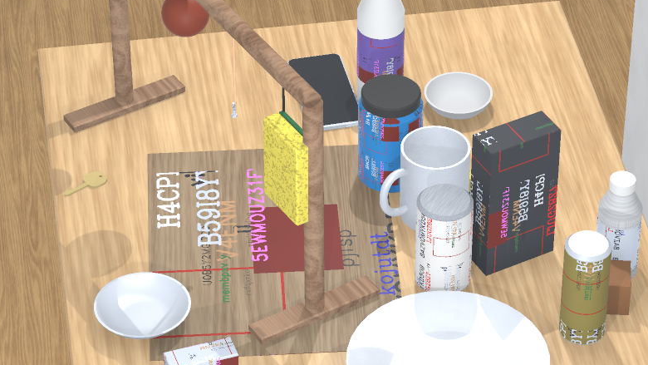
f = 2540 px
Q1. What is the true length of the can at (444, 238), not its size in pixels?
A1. 0.13 m

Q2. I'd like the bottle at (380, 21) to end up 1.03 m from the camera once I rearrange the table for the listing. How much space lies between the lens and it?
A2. 3.17 m

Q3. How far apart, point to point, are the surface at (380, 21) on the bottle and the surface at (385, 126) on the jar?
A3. 0.17 m

